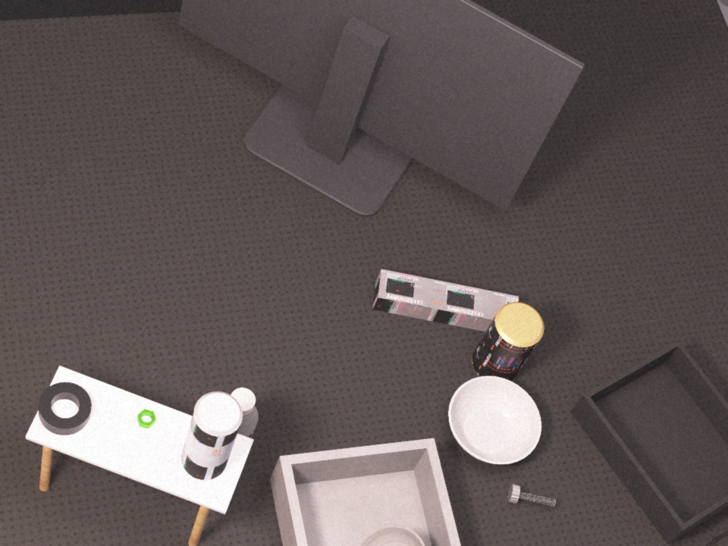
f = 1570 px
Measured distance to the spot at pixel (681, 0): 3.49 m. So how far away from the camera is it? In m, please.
3.49 m
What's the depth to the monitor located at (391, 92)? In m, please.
about 2.88 m
